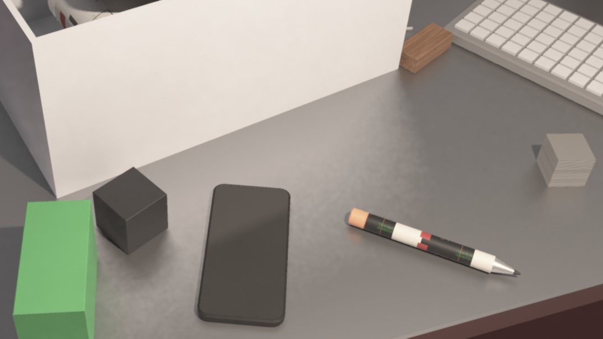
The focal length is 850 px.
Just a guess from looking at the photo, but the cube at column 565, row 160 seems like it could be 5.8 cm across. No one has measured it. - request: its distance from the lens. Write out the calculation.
Actual size ~ 5.3 cm
Edges: (536, 160), (596, 160)
Apparent size = 596 - 536 = 60 px
Distance = focal length * actual size / apparent size = 850 * 5.3 / 60 = 75.1 cm
